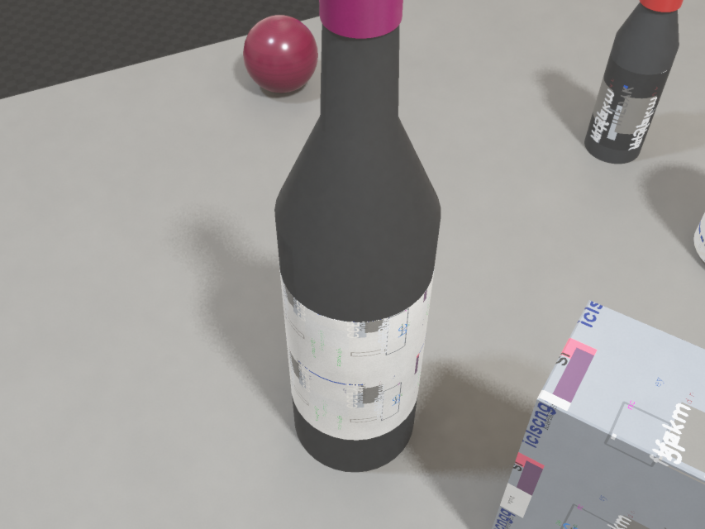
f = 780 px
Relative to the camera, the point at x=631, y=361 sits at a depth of 13.1 inches.
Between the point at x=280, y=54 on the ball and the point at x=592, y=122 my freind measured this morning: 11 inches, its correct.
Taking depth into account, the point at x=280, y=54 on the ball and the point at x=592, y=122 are 11 inches apart.
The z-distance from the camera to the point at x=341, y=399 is 16.8 inches.
